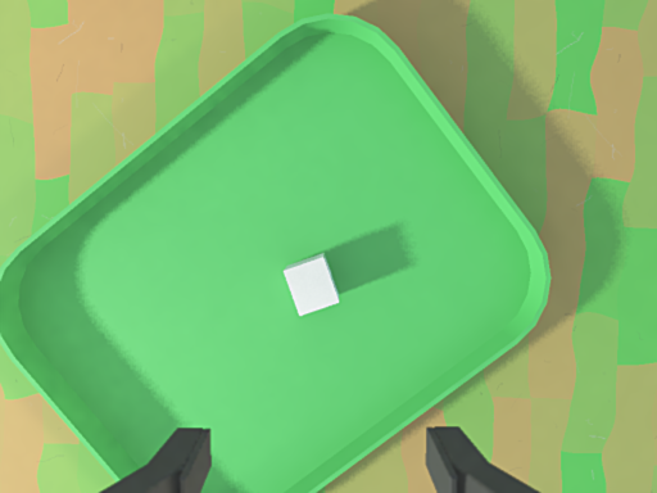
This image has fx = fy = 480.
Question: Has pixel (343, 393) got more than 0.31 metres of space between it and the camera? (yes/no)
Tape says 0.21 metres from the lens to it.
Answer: no

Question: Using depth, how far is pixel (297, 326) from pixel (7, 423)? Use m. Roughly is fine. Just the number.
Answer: 0.14

